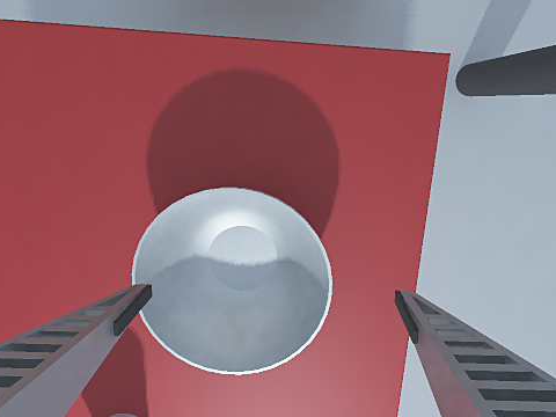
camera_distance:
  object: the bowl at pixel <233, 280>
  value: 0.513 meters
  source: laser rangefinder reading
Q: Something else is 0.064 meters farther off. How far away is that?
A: 0.577 meters
